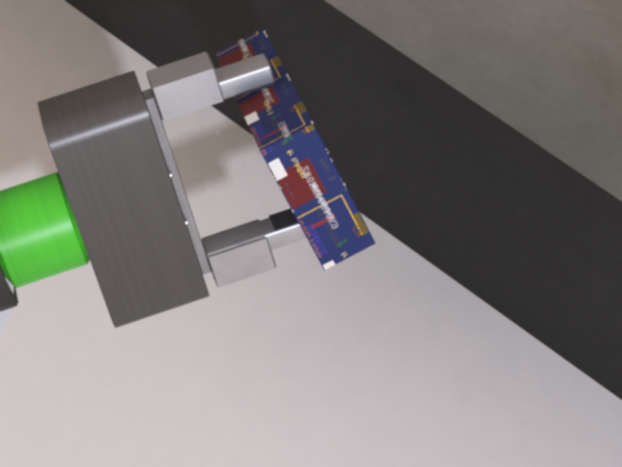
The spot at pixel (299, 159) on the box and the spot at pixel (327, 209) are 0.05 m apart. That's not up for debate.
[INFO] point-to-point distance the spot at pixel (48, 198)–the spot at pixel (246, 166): 0.54 m.
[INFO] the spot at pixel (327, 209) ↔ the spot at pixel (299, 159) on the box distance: 0.05 m.
